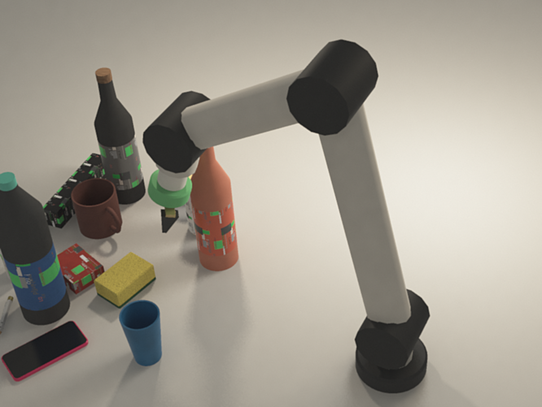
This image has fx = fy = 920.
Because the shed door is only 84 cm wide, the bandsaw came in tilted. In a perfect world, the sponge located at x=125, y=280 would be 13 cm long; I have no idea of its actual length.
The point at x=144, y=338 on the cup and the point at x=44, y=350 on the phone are 21 cm apart.
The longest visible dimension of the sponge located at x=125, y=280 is 10 cm.
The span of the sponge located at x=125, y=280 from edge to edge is 7 cm.
